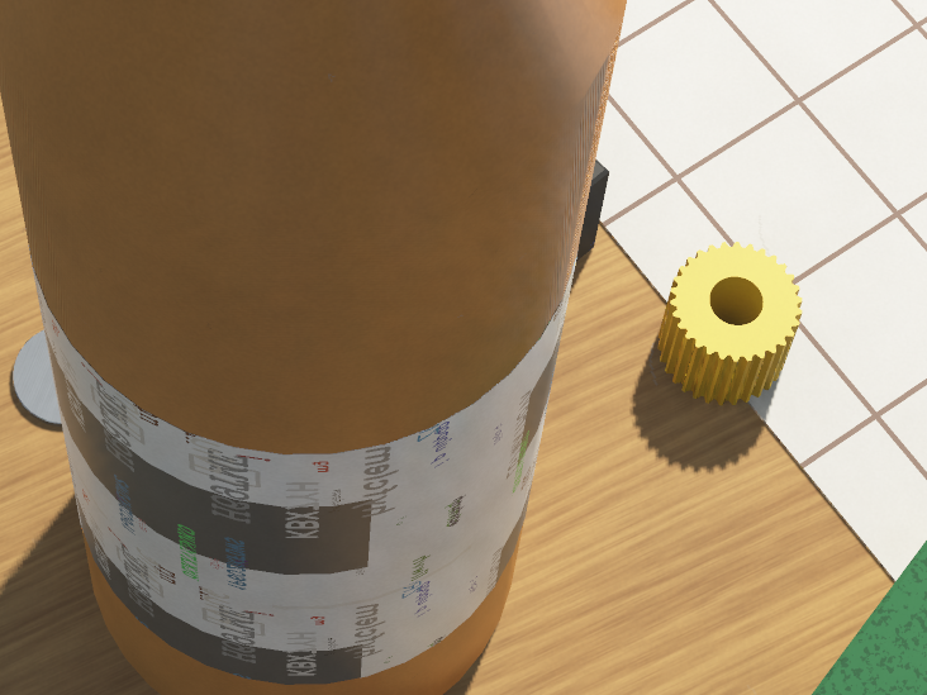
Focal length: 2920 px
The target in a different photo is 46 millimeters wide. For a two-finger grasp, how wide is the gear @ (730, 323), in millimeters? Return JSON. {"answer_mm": 26}
